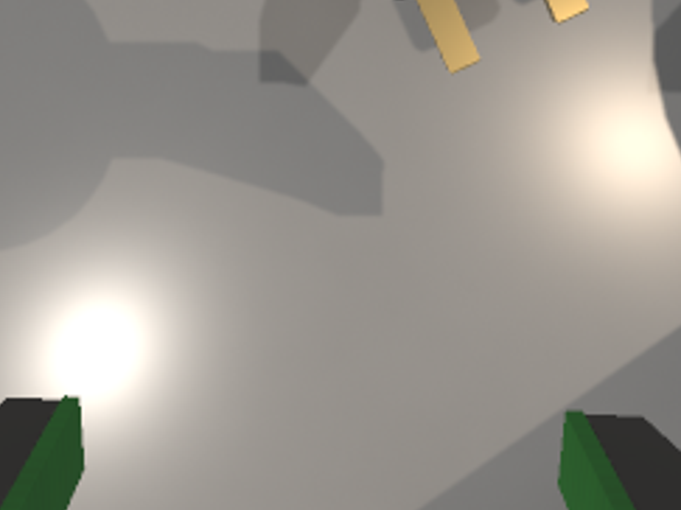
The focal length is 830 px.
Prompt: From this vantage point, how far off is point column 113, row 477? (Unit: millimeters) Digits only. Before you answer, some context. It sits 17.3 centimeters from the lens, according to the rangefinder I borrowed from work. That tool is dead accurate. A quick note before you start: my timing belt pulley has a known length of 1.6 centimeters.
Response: 173

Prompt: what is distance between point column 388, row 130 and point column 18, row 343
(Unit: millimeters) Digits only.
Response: 83

